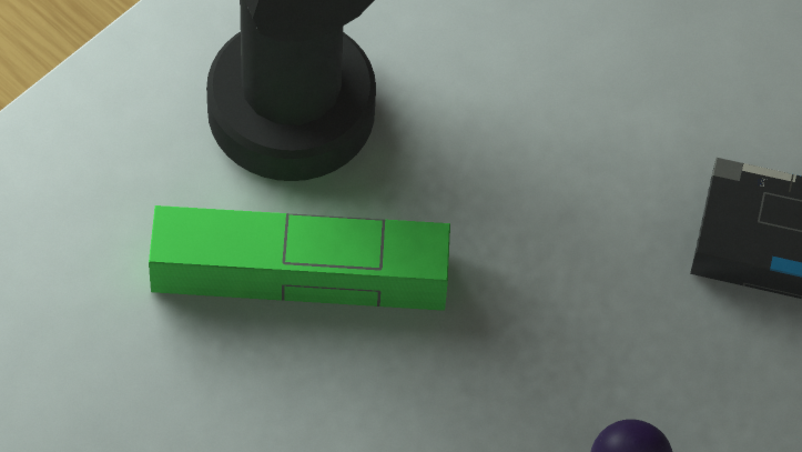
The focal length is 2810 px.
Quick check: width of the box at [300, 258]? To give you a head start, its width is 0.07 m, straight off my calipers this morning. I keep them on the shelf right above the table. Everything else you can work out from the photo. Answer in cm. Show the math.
Physical size = 7.0 cm (your figure)
There's nothing to calculate: the width is 7.0 cm.
